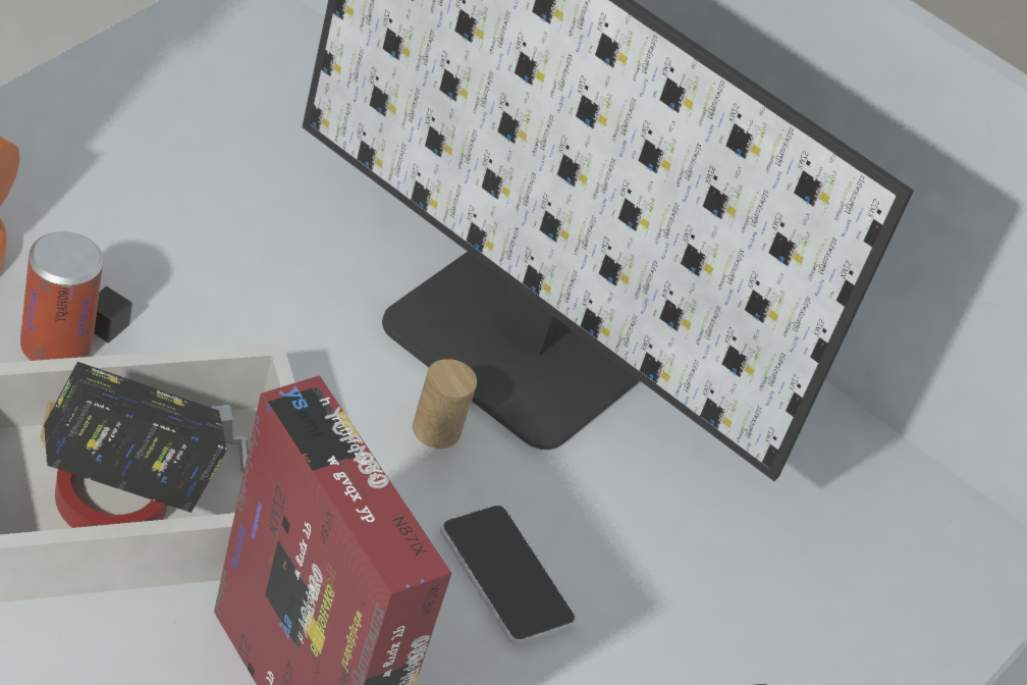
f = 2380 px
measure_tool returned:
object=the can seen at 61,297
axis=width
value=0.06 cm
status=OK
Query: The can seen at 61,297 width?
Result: I think there's been a mix-up: it looks like 0.06 m, not 0.06 cm.
